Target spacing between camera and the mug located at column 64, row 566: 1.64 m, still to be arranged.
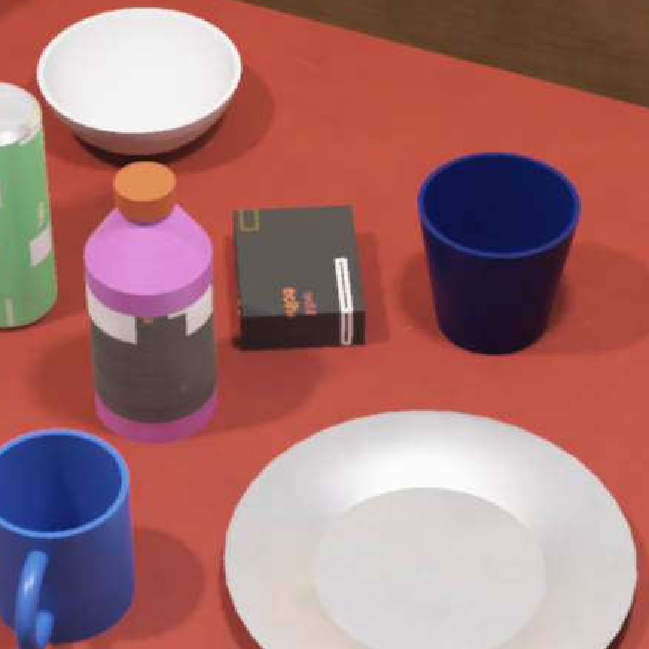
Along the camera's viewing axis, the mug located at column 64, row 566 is 1.25 m out.
